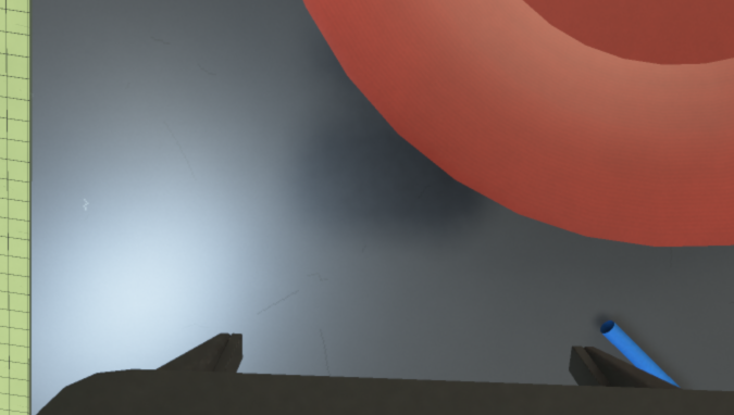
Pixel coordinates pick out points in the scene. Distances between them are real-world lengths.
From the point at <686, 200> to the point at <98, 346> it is 18.2 centimetres.
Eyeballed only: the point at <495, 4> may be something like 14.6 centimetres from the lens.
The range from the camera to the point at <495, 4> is 14.8 centimetres.
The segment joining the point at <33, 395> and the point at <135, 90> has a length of 10.9 centimetres.
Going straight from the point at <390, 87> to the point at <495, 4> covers 3.7 centimetres.
